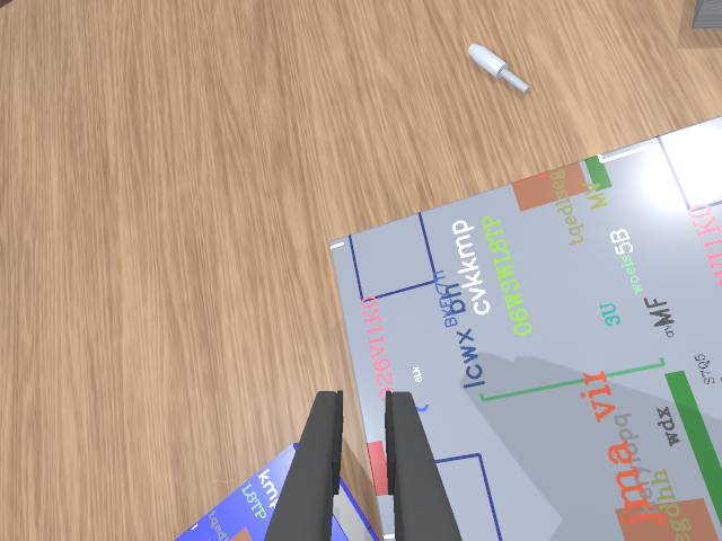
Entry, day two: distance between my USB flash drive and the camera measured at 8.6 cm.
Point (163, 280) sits 30.5 cm from the camera.
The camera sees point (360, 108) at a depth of 28.1 cm.
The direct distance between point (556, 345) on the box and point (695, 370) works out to 3.8 cm.
